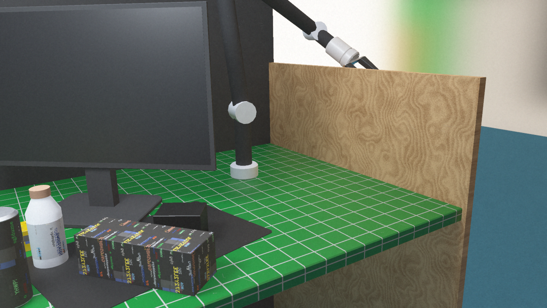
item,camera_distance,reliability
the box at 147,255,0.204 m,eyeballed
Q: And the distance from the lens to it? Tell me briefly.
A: I'd say 0.629 m.
